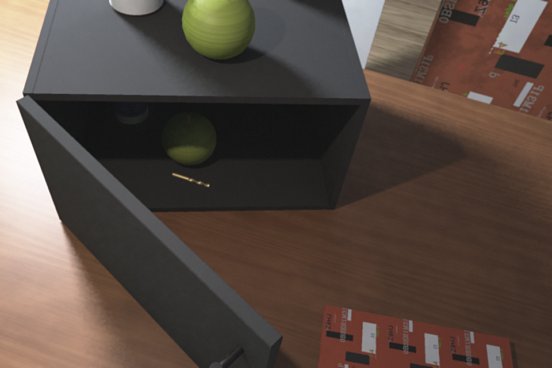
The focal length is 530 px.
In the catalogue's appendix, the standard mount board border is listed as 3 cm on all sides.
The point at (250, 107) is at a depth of 87 cm.
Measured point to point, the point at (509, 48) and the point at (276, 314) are 133 cm apart.
